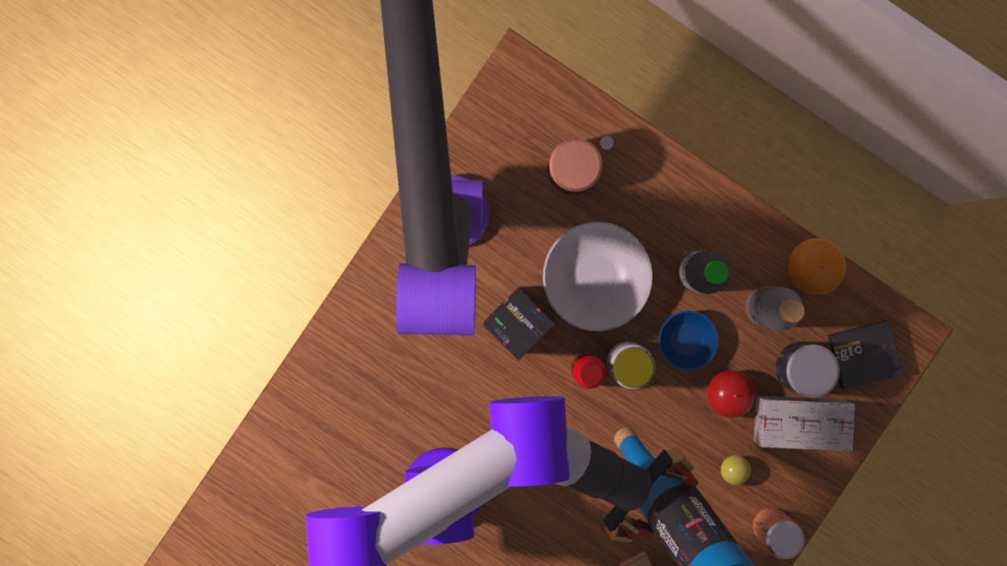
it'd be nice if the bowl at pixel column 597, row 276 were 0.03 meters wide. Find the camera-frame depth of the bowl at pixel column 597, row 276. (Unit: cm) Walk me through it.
Real span ≈ 15.5 cm
Opposite edges: (543, 276), (651, 276)
Span in the image = 651 - 543 = 108 px
Focal length ≈ 1700 px
Distance from the camera = focal length × real span / span in the image = 1700 × 15.5 / 108 = 244.0 cm
